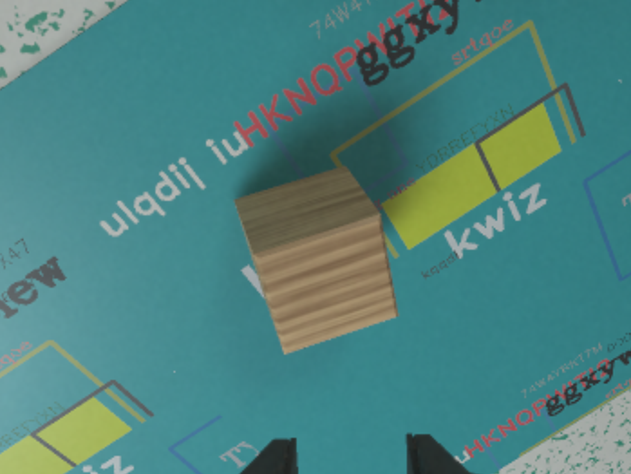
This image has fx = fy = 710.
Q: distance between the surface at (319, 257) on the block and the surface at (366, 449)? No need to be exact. 0.13 metres
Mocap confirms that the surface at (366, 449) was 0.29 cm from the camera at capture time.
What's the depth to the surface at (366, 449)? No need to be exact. Roughly 0.29 metres. The 0.29 cm figure must have the wrong number or unit.
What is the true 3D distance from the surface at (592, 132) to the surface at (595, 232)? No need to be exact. 0.04 metres
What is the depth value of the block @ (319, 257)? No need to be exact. 0.19 metres
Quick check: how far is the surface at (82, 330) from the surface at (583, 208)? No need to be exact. 0.18 metres
